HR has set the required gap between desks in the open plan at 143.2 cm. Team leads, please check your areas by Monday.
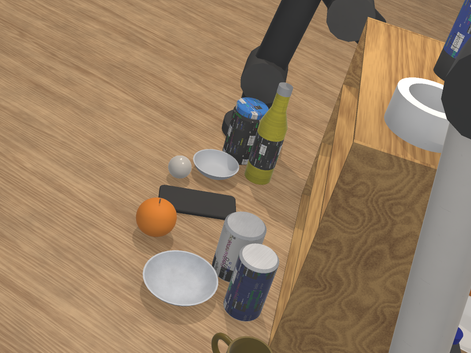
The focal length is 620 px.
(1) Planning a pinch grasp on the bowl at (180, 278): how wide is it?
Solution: approx. 12.5 cm
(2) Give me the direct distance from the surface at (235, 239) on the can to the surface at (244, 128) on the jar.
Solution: approx. 36.7 cm
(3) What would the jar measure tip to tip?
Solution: approx. 13.6 cm
